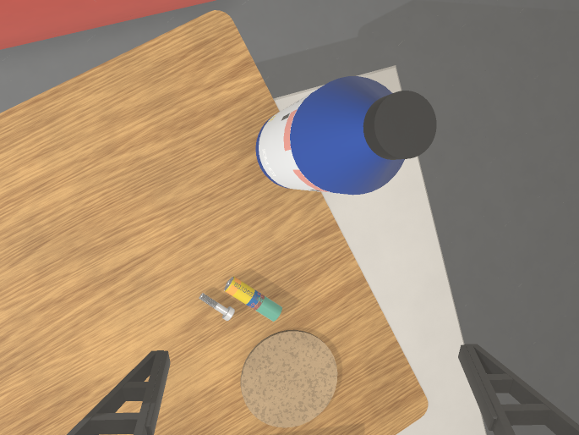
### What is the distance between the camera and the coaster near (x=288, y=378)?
432 mm

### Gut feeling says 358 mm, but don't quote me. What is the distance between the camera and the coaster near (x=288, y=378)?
432 mm

